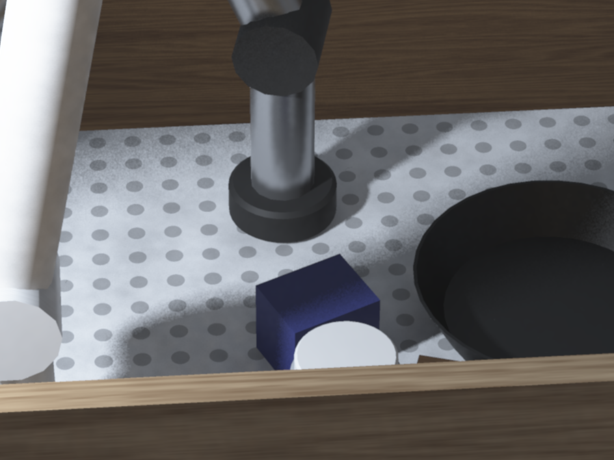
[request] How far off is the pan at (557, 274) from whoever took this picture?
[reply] 2.2 meters.
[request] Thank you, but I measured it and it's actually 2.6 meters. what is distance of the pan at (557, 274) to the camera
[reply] 2.6 meters.
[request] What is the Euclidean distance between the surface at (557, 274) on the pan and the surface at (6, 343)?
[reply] 0.63 meters.
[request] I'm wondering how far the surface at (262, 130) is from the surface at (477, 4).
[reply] 1.95 meters.
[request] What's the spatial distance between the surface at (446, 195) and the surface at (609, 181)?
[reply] 0.17 meters.
